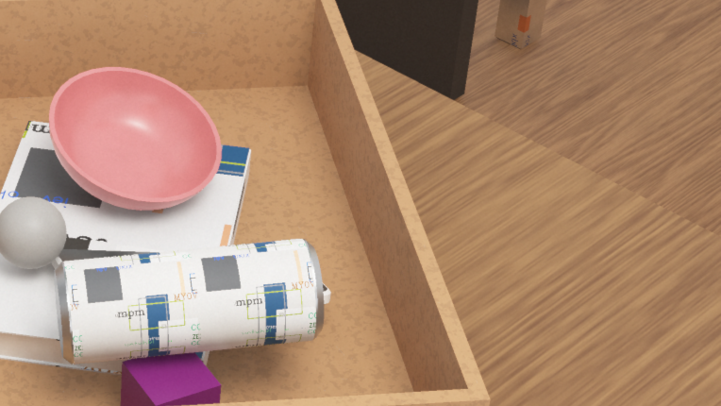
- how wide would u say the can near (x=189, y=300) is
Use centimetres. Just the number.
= 5.2
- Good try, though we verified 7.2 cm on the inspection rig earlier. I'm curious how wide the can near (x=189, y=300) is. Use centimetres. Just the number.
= 7.2
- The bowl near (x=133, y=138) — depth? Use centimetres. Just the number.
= 175.4
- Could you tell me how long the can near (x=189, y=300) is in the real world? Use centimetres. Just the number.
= 18.7
